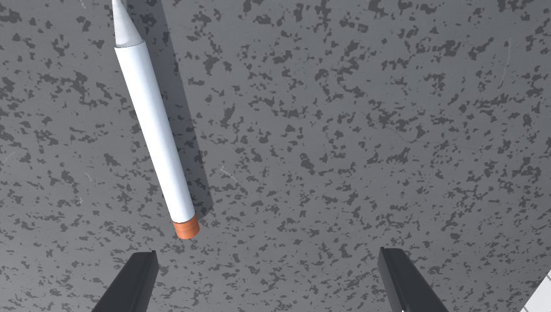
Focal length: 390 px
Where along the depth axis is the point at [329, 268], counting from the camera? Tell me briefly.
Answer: It's roughly 236mm from the lens.
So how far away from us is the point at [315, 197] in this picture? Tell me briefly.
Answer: The point at [315, 197] sits about 208mm away.
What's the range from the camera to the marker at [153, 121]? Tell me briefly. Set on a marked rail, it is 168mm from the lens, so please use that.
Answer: Depth: 168mm.
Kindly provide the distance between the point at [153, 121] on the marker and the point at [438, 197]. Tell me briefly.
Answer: Straight line: 155mm.
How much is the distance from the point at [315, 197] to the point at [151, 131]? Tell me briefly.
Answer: 91mm
